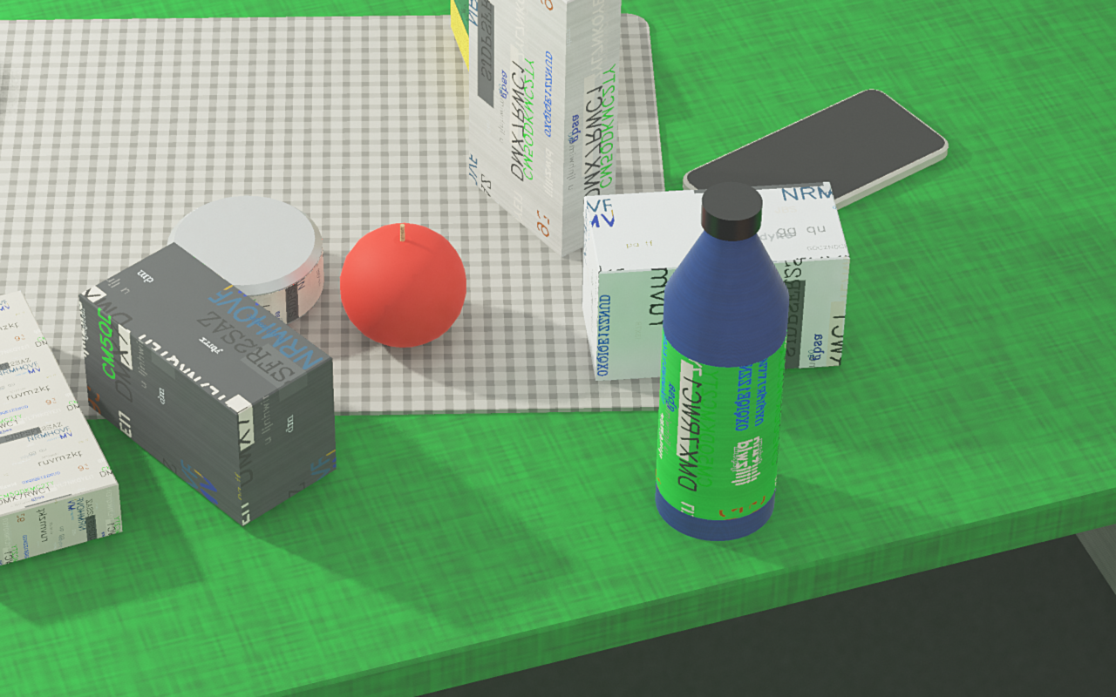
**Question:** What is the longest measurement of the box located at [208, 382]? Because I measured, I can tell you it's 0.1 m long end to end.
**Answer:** 0.1 m.

